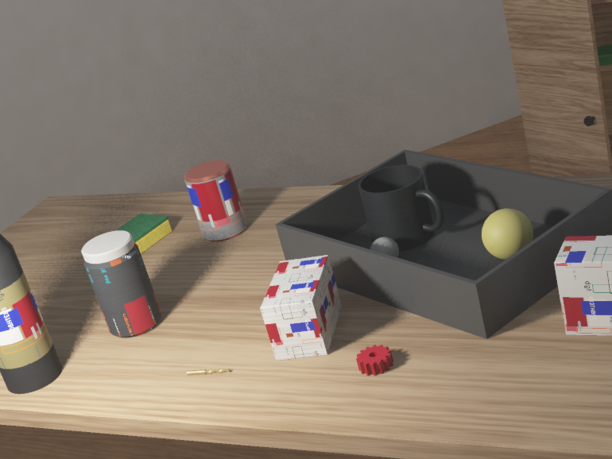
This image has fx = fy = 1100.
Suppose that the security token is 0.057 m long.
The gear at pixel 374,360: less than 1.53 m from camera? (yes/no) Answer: yes
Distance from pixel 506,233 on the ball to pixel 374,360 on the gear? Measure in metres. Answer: 0.26 m
